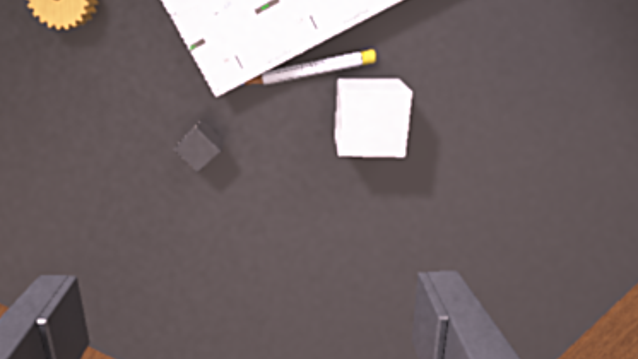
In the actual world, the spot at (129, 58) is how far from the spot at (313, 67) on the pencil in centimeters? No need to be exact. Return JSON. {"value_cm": 15}
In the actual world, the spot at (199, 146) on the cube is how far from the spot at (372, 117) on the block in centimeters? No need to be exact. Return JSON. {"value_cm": 14}
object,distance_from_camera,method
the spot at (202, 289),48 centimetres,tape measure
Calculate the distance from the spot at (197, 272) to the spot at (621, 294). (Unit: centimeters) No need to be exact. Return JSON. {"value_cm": 40}
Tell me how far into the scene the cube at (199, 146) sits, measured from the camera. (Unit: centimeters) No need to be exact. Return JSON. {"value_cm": 40}
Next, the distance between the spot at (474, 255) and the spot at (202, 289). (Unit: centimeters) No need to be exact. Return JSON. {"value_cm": 26}
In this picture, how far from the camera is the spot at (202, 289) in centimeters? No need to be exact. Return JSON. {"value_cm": 48}
